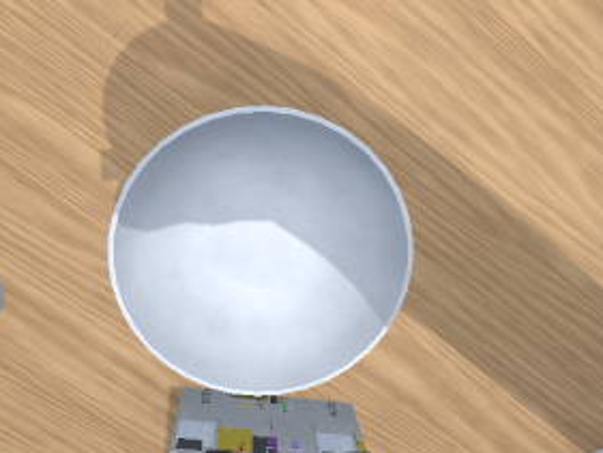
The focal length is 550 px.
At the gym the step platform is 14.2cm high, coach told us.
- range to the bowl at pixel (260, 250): 37.1cm
